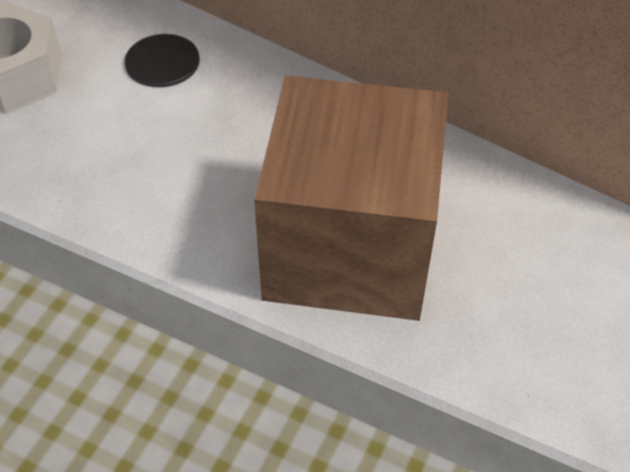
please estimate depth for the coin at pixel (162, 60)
32.2 cm
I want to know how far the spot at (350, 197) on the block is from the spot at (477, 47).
7.8 cm
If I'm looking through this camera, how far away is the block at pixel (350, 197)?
22.9 cm
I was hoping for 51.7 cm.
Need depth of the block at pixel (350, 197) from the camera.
22.9 cm
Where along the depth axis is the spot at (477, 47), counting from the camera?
27.7 cm
